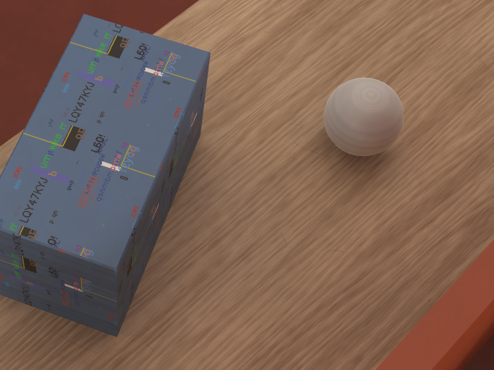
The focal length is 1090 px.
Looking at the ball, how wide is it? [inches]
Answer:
about 1.5 inches
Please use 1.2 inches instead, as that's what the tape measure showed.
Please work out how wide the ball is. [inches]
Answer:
1.2 inches
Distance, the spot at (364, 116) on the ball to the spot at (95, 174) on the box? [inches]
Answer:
about 4.5 inches
